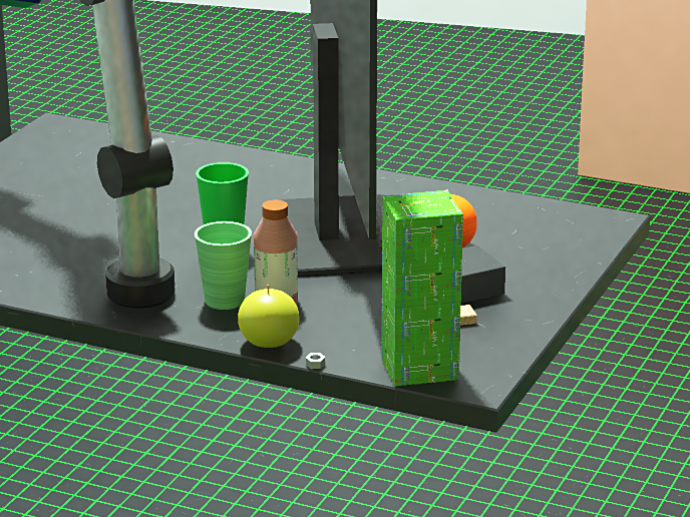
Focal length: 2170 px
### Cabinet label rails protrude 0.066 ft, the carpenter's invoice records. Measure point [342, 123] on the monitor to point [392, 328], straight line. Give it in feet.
Roughly 1.2 ft

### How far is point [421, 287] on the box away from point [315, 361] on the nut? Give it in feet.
Roughly 0.5 ft

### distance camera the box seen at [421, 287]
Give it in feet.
Roughly 7.8 ft

